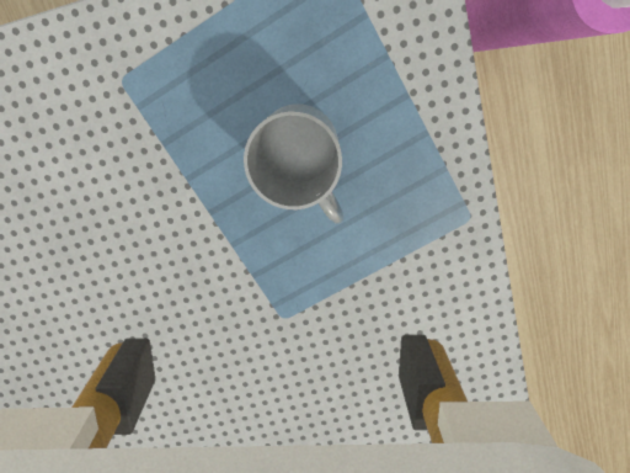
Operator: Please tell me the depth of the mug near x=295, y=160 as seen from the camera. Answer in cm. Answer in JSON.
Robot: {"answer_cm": 51.5}
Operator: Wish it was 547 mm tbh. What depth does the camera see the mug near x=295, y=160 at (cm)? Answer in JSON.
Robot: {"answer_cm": 51.5}
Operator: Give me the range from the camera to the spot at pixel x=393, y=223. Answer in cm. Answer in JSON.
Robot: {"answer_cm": 53.9}
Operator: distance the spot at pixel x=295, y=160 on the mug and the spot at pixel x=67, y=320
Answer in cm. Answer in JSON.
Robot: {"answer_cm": 33.2}
